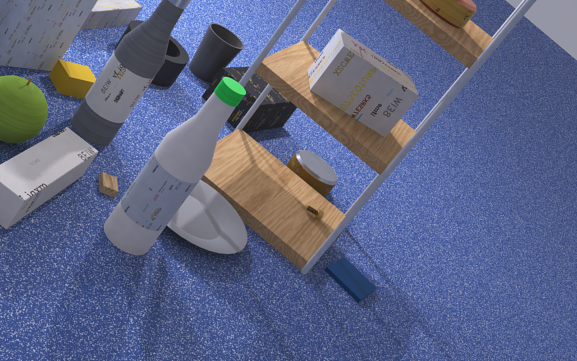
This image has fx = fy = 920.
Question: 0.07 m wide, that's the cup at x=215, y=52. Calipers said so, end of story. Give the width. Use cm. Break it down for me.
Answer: True size = 7.0 cm (as stated)
No estimate is needed, so the answer is 7.0 cm.
